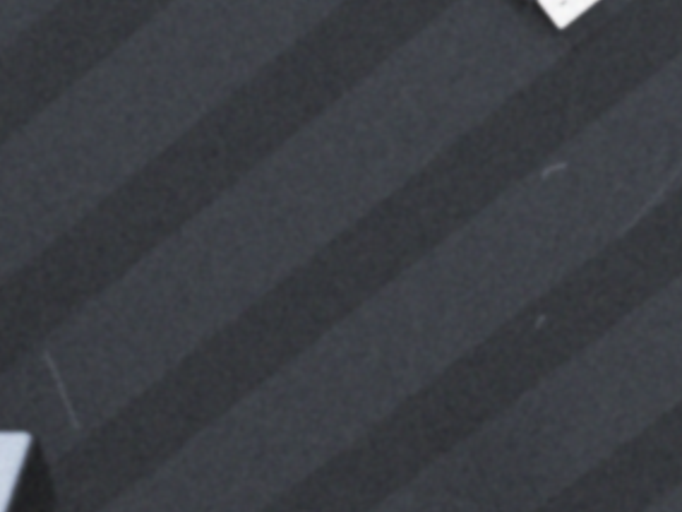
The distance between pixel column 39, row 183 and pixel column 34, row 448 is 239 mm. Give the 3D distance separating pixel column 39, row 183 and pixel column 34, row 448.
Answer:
It comes to 239 mm.
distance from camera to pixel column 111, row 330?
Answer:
It's 405 mm away.
